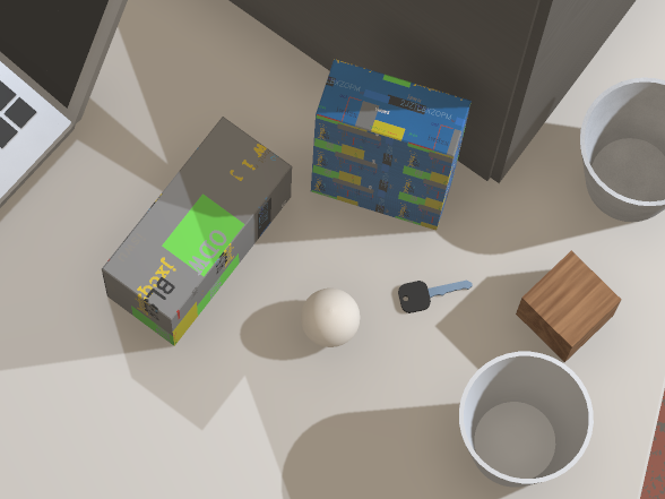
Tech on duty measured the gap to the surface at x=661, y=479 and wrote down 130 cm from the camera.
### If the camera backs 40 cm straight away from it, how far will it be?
170 cm

